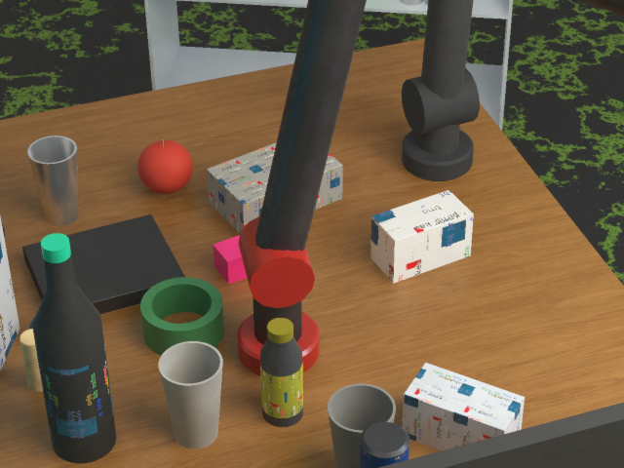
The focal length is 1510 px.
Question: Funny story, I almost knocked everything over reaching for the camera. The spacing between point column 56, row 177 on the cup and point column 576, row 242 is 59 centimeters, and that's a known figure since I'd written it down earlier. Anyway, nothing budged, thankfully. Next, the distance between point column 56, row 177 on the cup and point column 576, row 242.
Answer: 59 centimeters.

